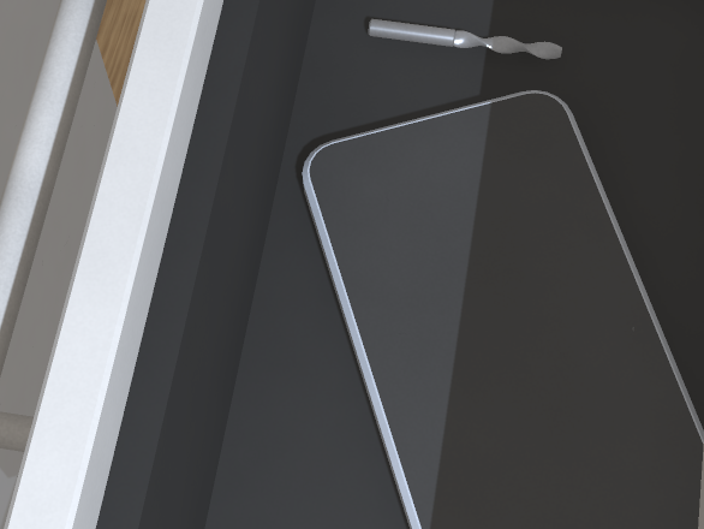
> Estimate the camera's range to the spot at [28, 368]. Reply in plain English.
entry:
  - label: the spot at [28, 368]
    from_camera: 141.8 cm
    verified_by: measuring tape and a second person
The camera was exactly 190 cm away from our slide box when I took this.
141.8 cm.
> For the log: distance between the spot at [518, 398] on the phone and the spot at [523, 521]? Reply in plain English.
It comes to 3 cm.
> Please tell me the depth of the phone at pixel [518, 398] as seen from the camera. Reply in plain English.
Depth: 33.3 cm.
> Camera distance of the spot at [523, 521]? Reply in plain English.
The camera is 32 cm from the spot at [523, 521].
